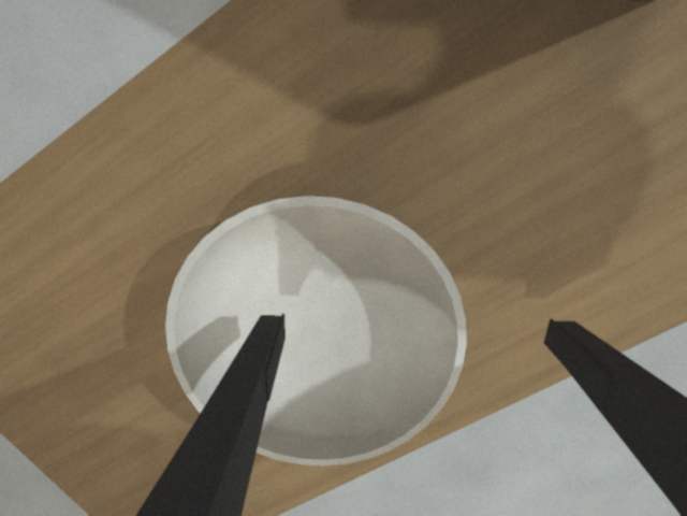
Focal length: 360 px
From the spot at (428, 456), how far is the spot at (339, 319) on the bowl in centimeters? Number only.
8.9
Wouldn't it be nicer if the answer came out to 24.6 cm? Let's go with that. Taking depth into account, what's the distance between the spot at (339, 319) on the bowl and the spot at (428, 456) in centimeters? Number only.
8.9
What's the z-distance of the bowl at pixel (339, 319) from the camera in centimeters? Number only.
15.3
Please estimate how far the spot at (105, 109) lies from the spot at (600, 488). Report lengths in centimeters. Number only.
28.3
